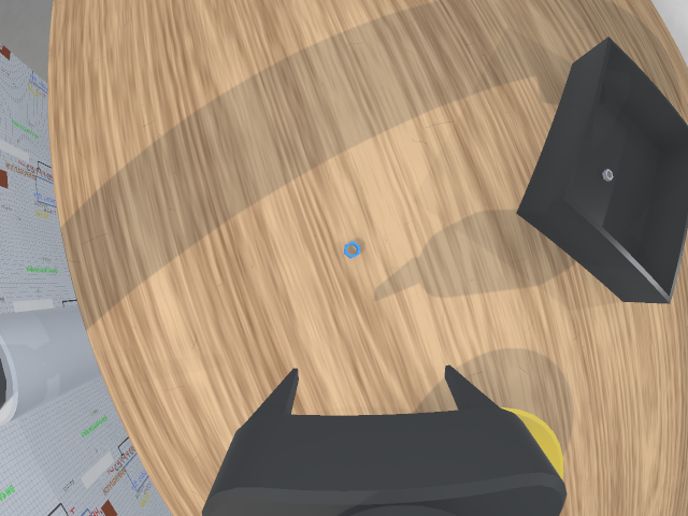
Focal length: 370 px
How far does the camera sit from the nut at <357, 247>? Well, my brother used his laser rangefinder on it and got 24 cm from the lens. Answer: 24 cm
